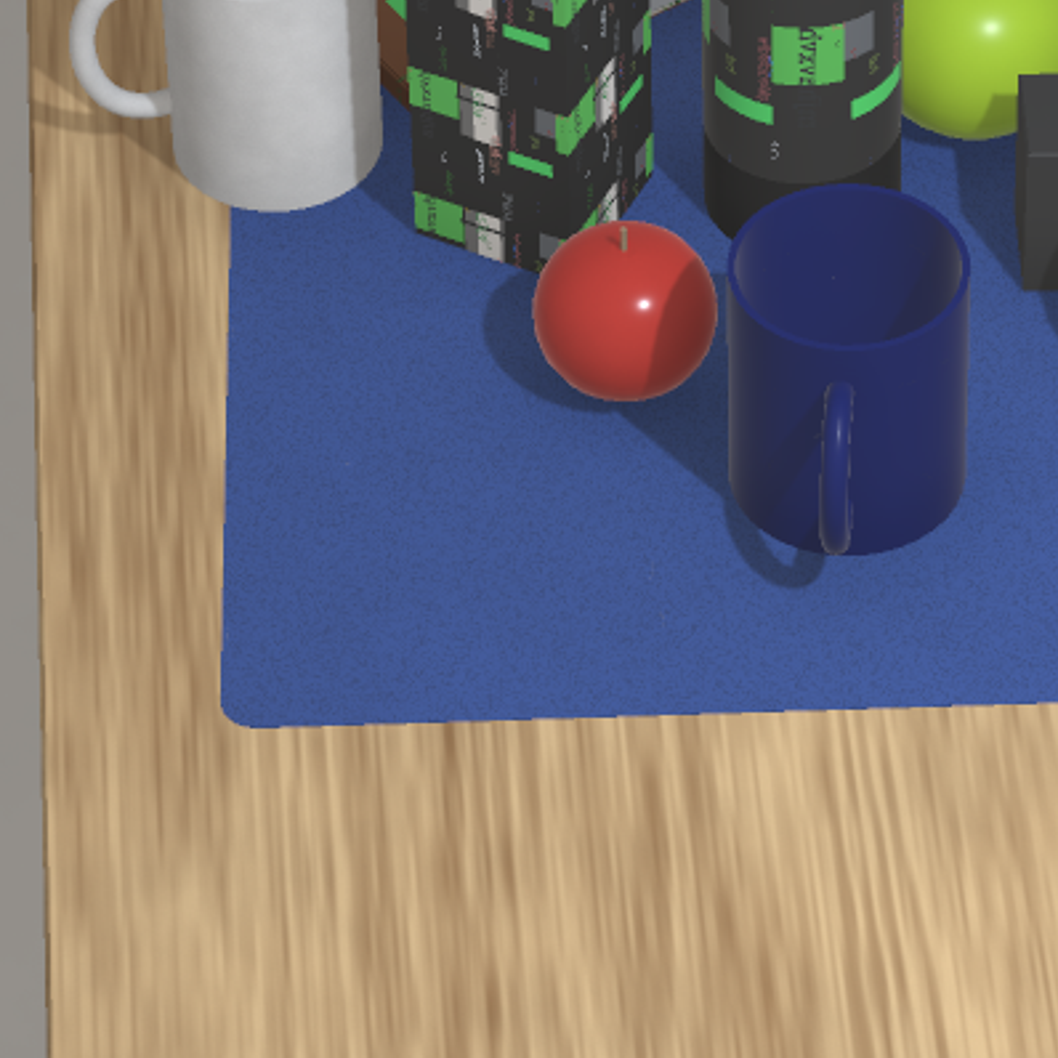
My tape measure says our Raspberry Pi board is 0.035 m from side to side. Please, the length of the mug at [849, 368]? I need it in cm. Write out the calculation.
Depth: about 261.7 cm
Edges: (849, 184), (849, 554)
Size in pixels = 554 - 184 = 370 px
Focal length: about 7210 px
Actual size = depth * size in pixels / focal length = 261.7 * 370 / 7210 = 13.4 cm
